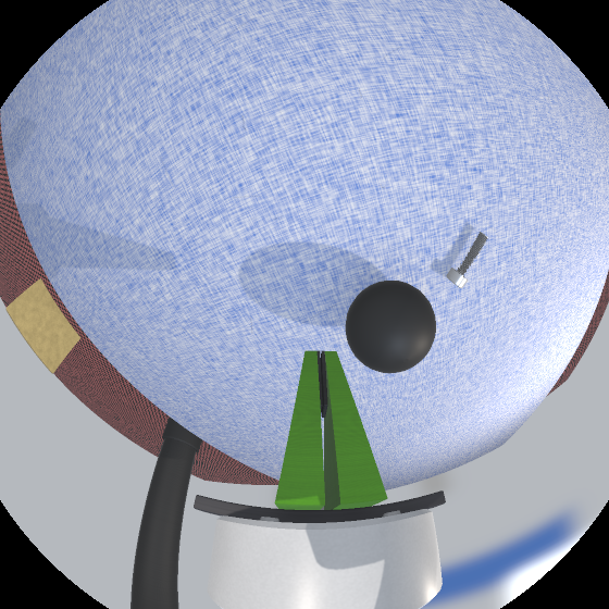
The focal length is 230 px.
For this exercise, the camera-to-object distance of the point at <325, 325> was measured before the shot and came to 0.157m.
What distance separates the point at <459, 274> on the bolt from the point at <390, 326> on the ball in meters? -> 0.07 m
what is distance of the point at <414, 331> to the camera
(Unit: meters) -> 0.097 m
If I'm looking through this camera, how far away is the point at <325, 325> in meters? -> 0.157 m
